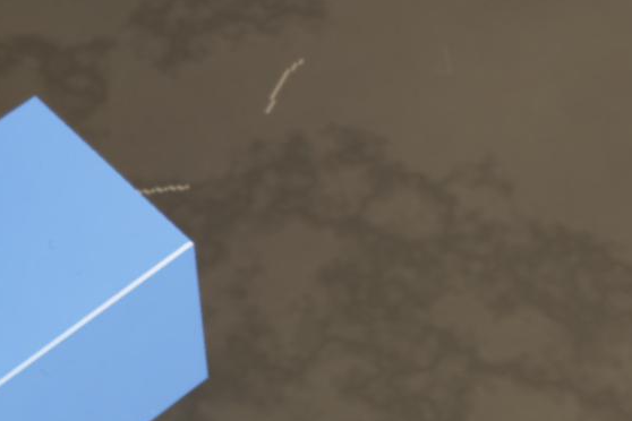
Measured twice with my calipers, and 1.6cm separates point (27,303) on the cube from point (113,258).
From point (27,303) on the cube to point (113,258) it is 1.6cm.
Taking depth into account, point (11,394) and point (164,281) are 3.2cm apart.
